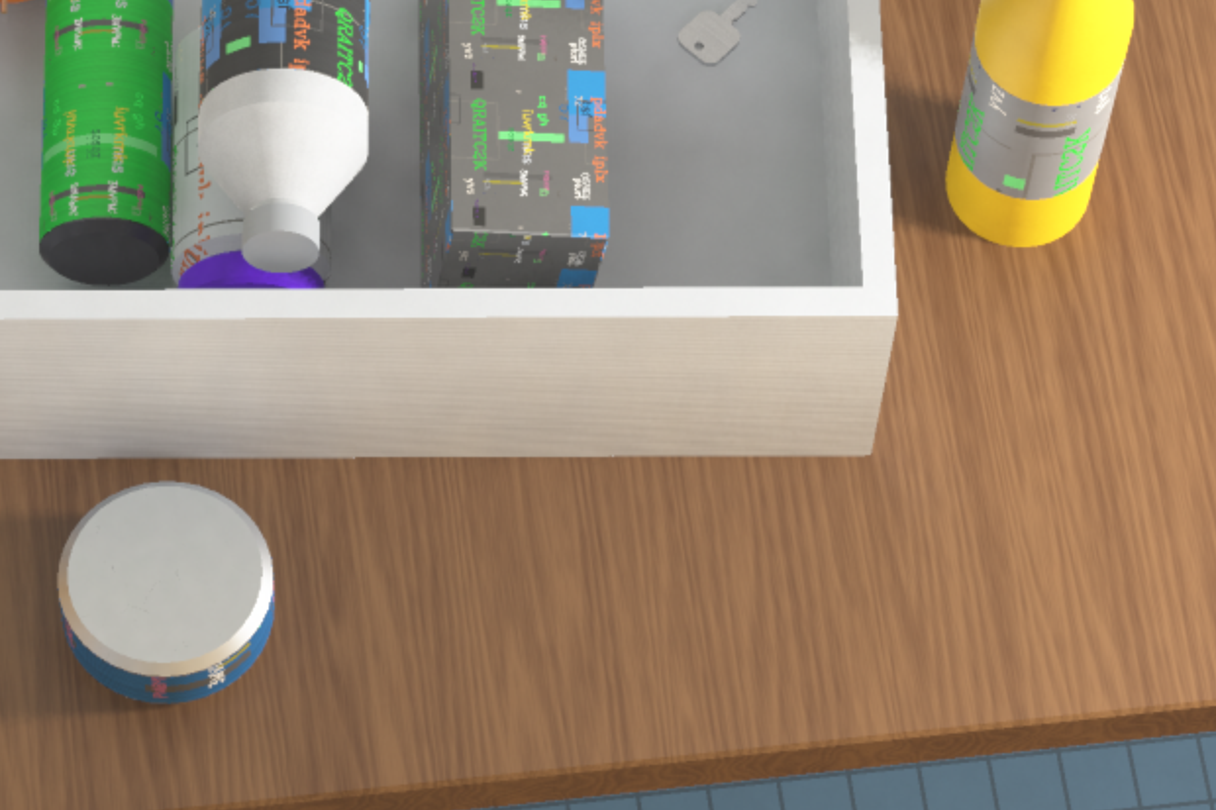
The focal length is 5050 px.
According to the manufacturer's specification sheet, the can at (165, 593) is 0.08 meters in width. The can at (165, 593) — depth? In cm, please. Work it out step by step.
Real size ≈ 8.0 cm (given)
Edges: (61, 604), (274, 580)
Size in the image = √((274 − 61)² + (604 − 580)²) = 214 px
Distance from the camera = focal length × real size / size in the image = 5050 × 8.0 / 214 = 188.8 cm
